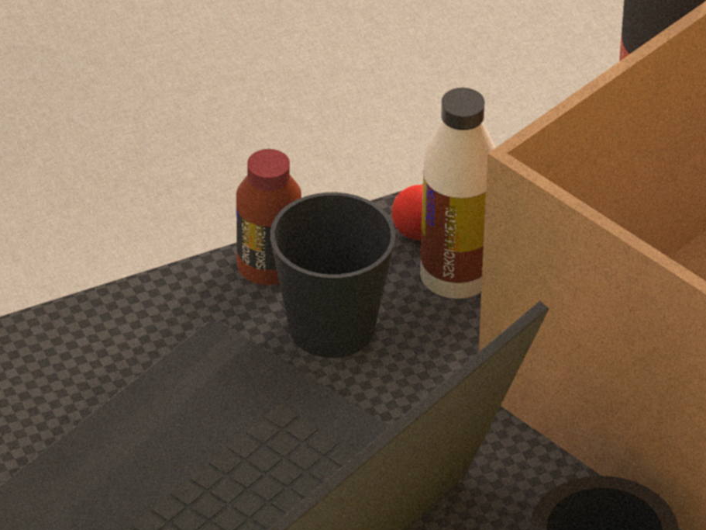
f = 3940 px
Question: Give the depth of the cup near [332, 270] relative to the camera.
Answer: 2.78 meters.

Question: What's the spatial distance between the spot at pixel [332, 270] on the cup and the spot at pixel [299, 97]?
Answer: 1.39 meters.

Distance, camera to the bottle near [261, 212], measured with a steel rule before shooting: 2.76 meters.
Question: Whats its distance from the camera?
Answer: 2.76 meters.

